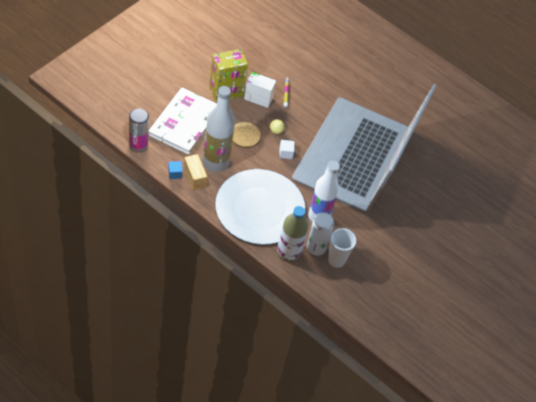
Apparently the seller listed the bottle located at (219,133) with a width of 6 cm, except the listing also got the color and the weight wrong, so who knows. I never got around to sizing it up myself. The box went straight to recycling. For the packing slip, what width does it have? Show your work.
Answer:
Depth ≈ 275.3 cm
Endpoints: (206, 127), (233, 130)
Size in the image = √((233 − 206)² + (130 − 127)²) = 27 px
Focal length ≈ 1040 px
Real size = depth × size in the image / focal length = 275.3 × 27 / 1040 = 7.1 cm
